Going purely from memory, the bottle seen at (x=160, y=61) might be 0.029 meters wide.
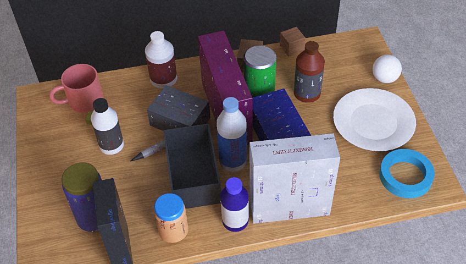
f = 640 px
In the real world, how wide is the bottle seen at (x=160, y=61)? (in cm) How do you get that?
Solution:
Distance ≈ 148.2 cm
Edges: (147, 61), (174, 57)
Span in pixels = sqrt((174 - 147)^2 + (61 - 57)^2) = 27 px
Actual span = distance * span in pixels / focal length = 148.2 * 27 / 640 = 6.3 cm
